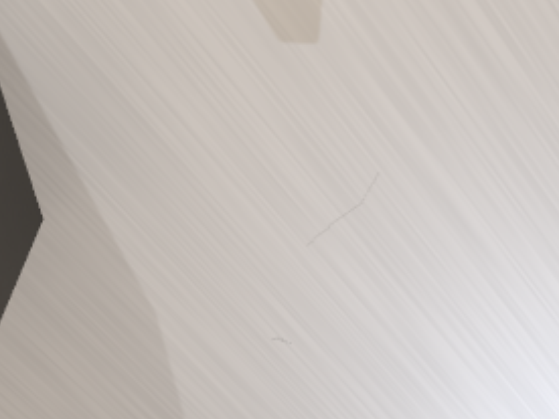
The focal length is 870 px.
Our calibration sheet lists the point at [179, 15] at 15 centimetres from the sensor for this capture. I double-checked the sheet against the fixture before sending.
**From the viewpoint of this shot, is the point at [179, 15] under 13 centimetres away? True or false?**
False.

